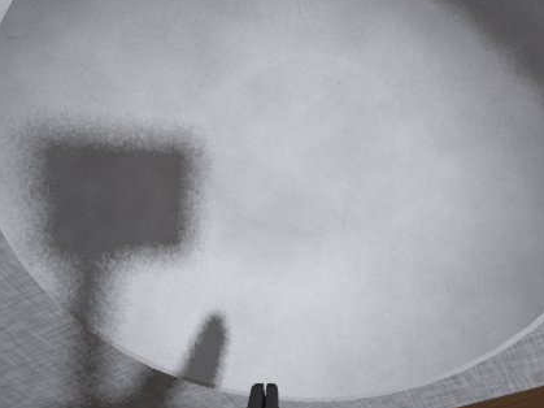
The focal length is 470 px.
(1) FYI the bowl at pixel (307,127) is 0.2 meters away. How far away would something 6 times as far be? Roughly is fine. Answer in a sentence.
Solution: Going by the figure you gave, it's 1.2 meters.
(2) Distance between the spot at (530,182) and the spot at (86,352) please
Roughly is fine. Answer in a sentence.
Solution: I get 0.28 meters.
